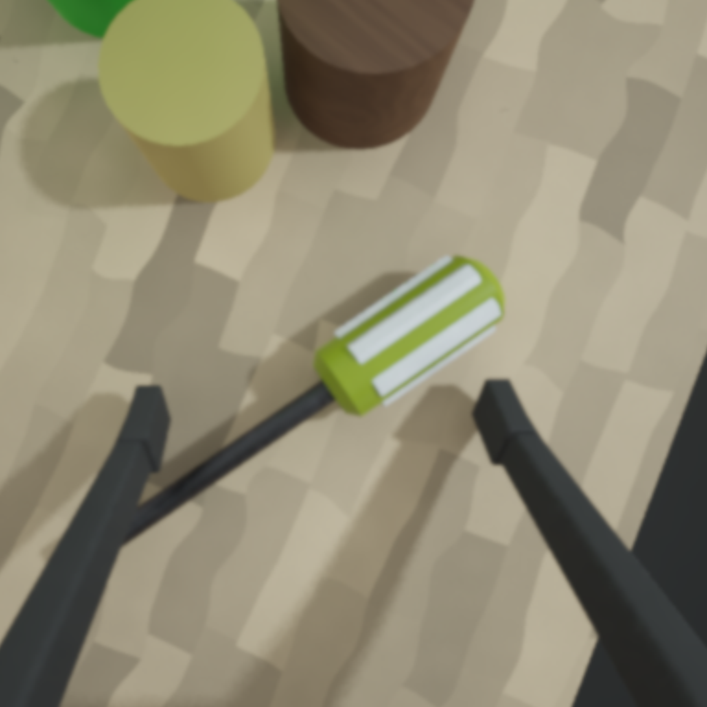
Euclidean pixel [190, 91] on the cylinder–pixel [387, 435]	0.105 meters
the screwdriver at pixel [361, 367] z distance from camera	0.118 meters
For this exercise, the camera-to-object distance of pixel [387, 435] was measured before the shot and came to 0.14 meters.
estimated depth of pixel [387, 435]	0.14 meters
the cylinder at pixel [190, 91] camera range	0.107 meters
